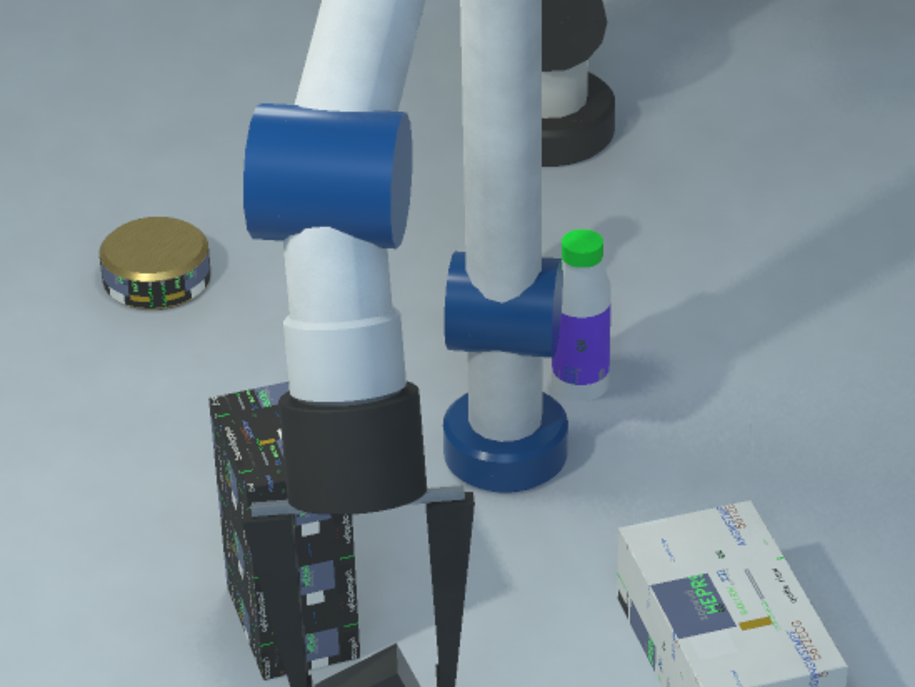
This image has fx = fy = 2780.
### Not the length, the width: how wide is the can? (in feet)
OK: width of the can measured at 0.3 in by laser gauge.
That 0.3 in doesn't fit this picture. I'd estimate 0.3 feet.

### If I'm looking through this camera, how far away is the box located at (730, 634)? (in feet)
Its depth is about 5.8 feet.

